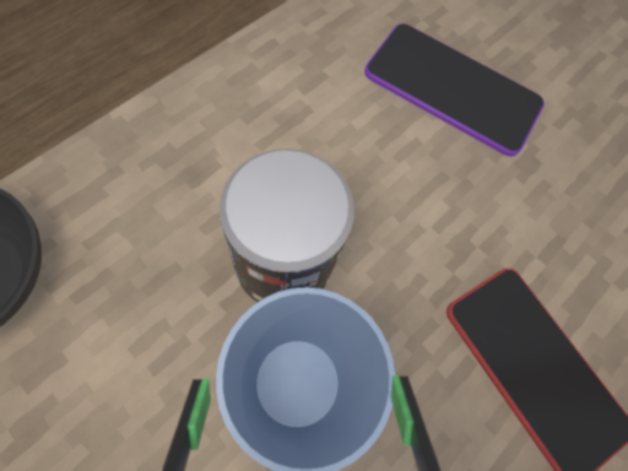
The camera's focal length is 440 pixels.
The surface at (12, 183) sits 344mm from the camera.
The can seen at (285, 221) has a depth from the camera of 233mm.
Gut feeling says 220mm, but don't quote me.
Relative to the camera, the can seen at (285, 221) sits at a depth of 233mm.
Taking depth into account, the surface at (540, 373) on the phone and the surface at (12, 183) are 426mm apart.
